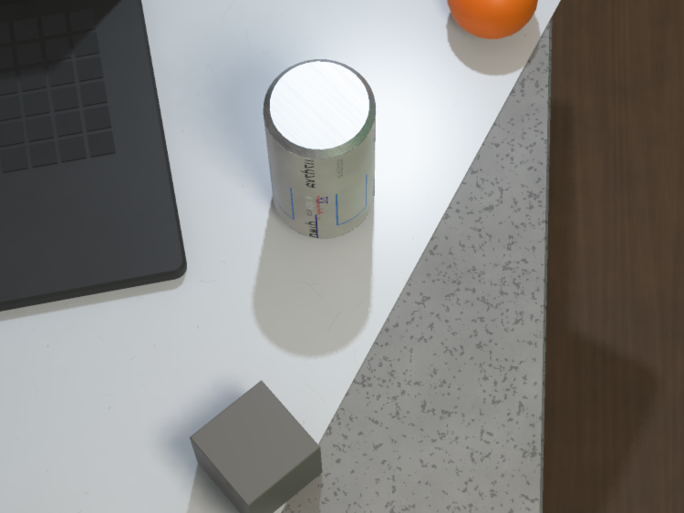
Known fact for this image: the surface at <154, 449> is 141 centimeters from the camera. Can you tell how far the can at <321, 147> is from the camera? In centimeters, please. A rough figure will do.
133 centimeters
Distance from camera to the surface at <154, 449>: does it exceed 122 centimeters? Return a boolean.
true
